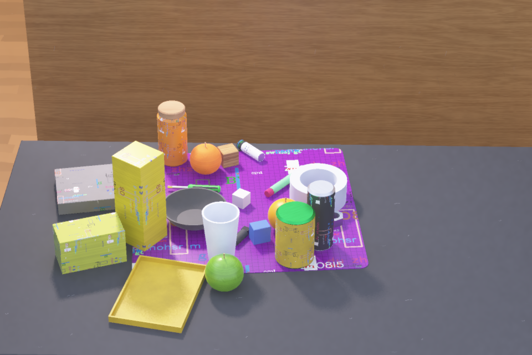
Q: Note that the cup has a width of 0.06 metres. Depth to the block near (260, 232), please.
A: 2.48 metres
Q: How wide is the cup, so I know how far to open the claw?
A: 0.06 metres
